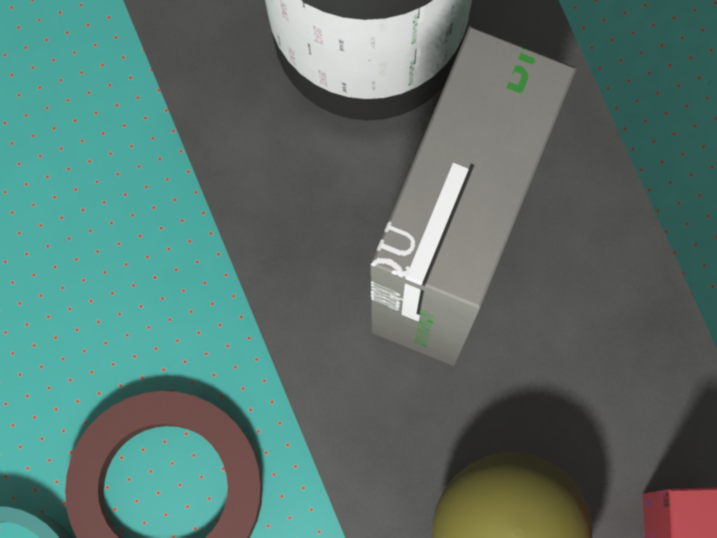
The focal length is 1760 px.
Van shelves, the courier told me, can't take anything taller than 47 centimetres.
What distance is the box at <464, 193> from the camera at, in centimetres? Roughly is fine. 59 centimetres
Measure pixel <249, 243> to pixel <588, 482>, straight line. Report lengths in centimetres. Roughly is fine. 18 centimetres
